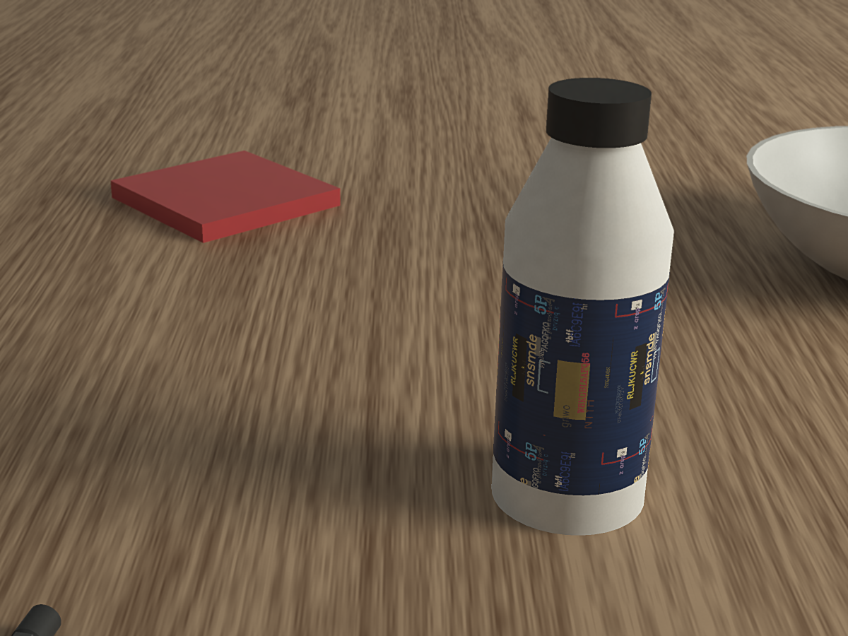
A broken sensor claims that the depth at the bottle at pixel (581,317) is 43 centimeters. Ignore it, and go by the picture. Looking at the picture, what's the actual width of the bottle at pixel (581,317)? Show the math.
Depth ~ 39.0 cm
Edge pixels: (501, 298), (664, 314)
Span in pixels = sqrt((664 - 501)**2 + (314 - 298)**2) = 164 px
Focal length ~ 1270 px
Physical span = depth * span in pixels / focal length = 39.0 * 164 / 1270 = 5.0 cm
